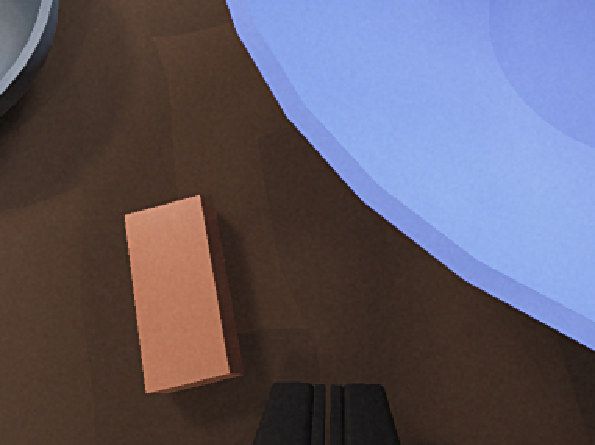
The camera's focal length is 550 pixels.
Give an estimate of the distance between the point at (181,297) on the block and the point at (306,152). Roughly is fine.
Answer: 2 inches
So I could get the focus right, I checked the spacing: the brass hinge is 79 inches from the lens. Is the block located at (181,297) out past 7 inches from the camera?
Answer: no
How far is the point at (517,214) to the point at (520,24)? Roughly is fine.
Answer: 2 inches
